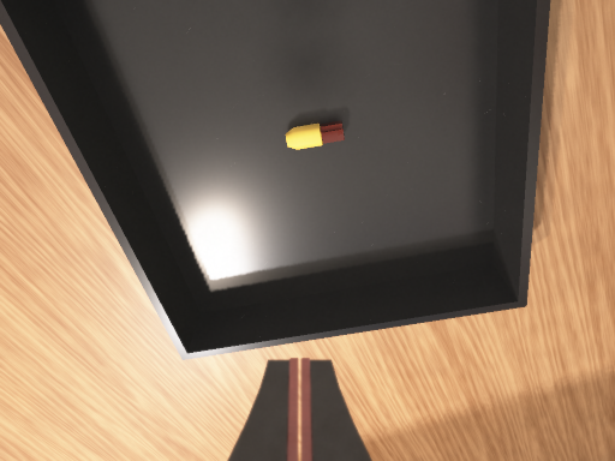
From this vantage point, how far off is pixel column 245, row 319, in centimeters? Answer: 34.6cm
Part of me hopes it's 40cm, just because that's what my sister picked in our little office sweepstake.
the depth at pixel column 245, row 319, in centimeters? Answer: 34.6cm
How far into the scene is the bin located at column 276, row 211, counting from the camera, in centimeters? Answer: 31.3cm
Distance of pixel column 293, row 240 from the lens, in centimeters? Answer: 32.7cm
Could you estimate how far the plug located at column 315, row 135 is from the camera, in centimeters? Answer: 26.9cm
